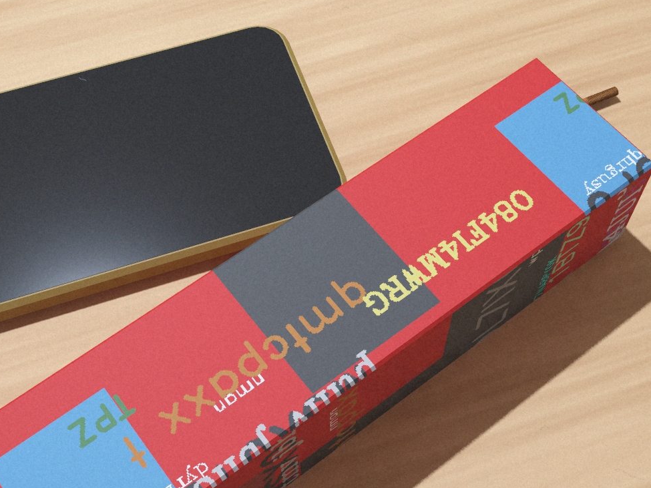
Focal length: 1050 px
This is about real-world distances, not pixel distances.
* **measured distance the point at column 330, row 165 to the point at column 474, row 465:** 3.8 inches
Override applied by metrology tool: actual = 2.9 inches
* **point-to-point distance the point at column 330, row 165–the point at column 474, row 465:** 2.9 inches
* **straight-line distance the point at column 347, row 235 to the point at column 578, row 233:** 1.9 inches
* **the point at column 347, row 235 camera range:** 8 inches
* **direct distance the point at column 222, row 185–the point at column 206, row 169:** 0.2 inches
